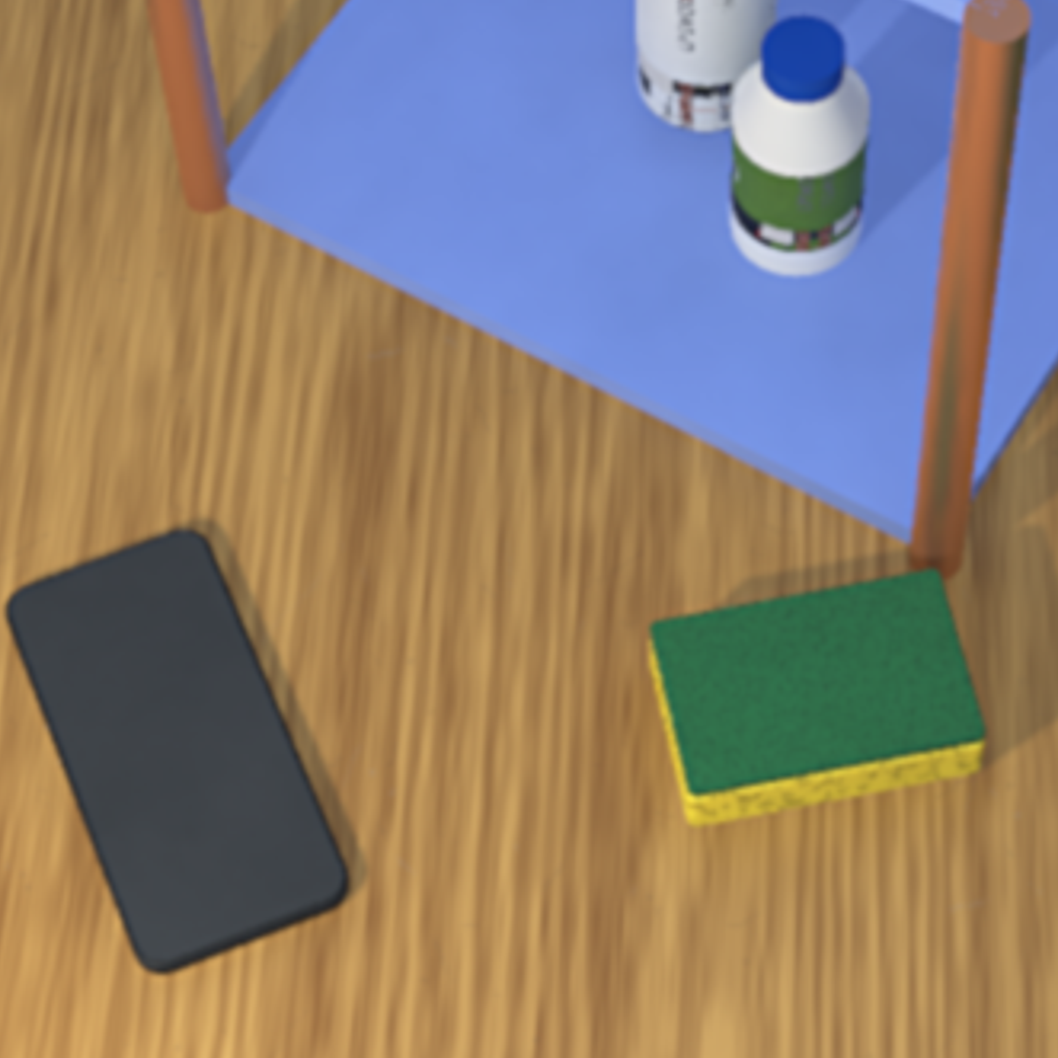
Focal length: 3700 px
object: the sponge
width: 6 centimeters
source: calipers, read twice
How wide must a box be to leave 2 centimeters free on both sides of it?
10 centimeters.

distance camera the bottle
About 111 centimeters.

